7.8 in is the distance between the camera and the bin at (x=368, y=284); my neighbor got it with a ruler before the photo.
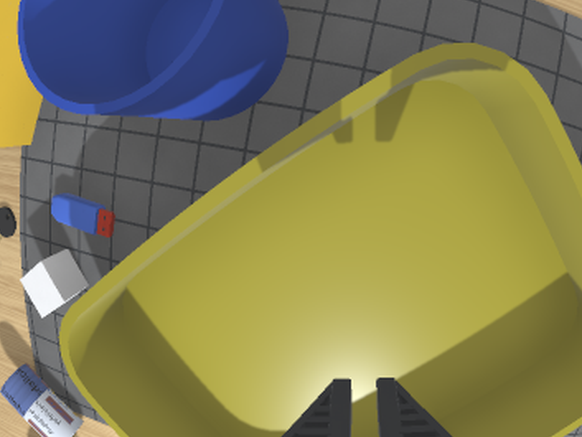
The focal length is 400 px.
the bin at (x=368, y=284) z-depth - 7.8 in.
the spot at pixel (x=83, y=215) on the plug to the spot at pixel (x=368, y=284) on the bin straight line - 6.3 in.
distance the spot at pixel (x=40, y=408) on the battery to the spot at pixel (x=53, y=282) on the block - 4.3 in.
